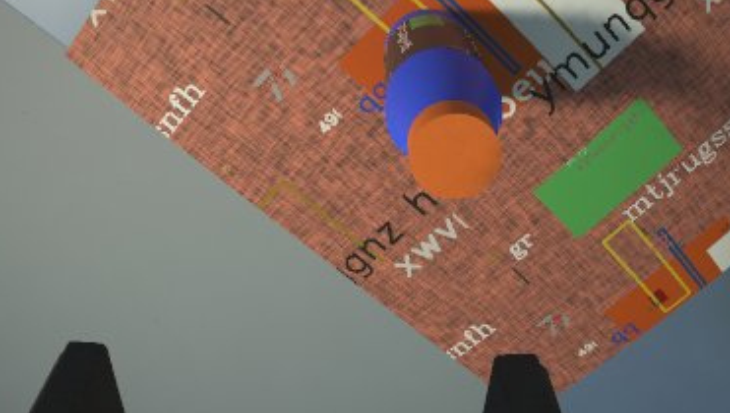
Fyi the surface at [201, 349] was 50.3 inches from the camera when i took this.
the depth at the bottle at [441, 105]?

roughly 8.4 inches

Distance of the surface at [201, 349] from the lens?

50.3 inches

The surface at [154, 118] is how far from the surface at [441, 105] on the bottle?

roughly 8.1 inches

